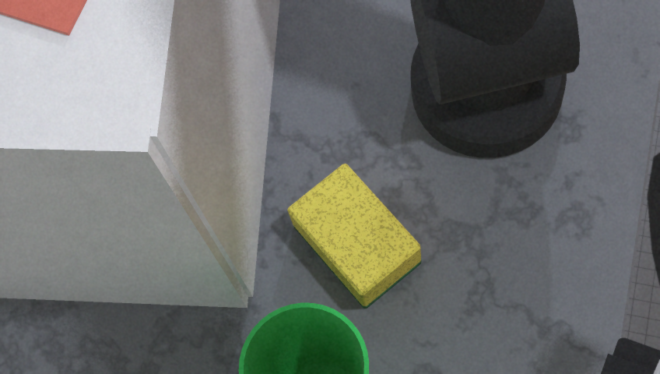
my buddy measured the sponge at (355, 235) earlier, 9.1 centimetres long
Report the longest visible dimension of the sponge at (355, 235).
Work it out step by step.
Physical span = 9.1 cm (given)
So the length is 9.1 cm.
